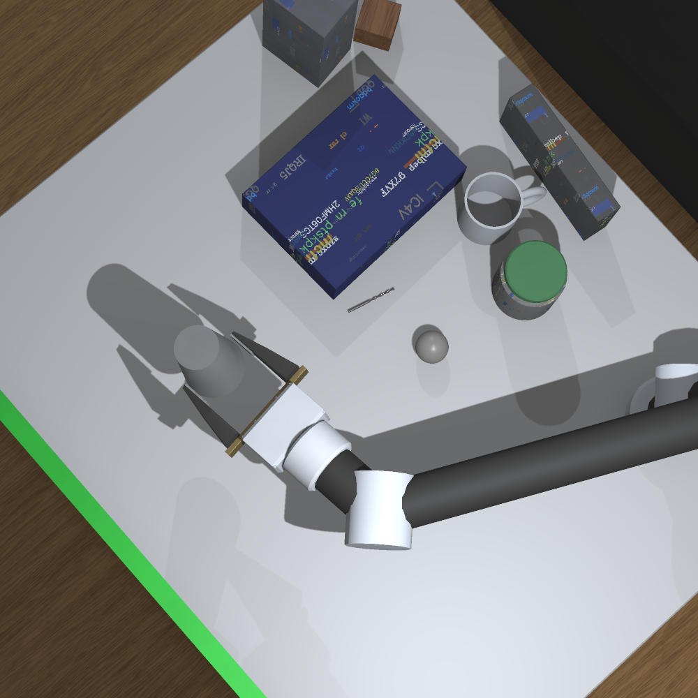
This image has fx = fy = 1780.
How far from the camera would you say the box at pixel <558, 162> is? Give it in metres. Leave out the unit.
2.1
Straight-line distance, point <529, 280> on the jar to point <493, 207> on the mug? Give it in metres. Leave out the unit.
0.15
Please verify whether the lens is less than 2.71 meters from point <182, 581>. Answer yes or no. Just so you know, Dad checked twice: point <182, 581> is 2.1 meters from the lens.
yes
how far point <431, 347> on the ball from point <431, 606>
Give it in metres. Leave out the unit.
0.31
